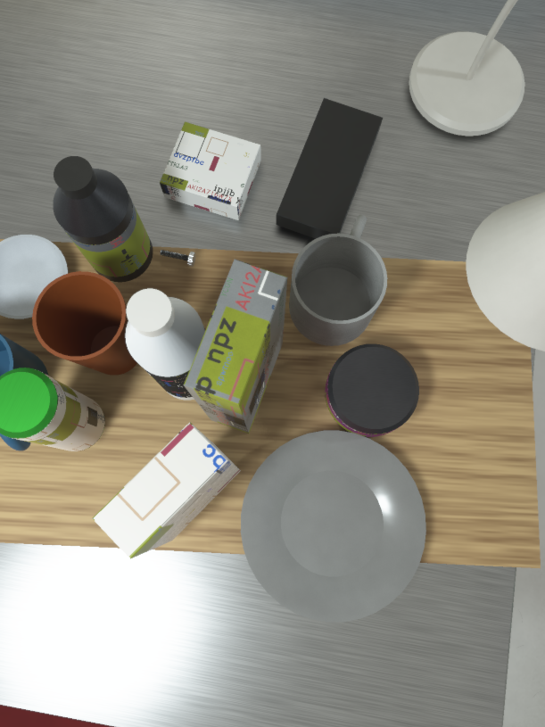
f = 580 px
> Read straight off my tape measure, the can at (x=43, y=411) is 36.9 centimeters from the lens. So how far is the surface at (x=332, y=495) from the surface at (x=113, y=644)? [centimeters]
20.5 centimeters
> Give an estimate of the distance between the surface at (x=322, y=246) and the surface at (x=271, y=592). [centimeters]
27.4 centimeters
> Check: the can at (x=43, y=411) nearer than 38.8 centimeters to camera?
Yes
